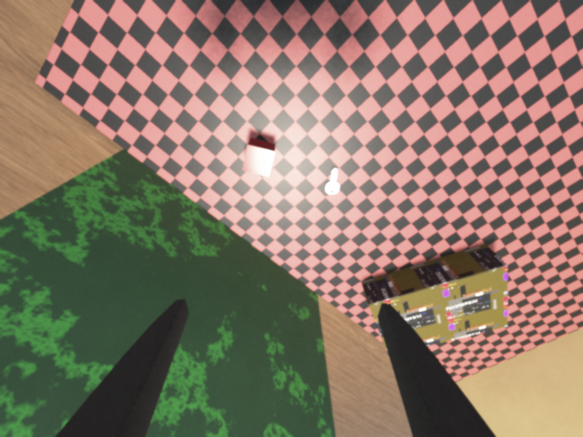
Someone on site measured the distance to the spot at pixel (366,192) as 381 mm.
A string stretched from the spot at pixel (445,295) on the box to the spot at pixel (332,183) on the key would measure 249 mm.
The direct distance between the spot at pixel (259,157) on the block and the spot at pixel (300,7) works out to 155 mm.
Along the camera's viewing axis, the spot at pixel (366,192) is 381 mm out.
